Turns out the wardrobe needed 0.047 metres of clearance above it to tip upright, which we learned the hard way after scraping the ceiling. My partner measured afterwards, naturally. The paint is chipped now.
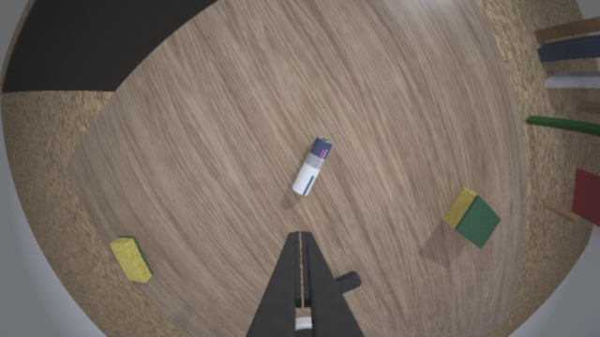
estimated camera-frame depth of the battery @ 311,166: 0.247 metres.
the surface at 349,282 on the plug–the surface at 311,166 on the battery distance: 0.191 metres.
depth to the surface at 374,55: 0.233 metres.
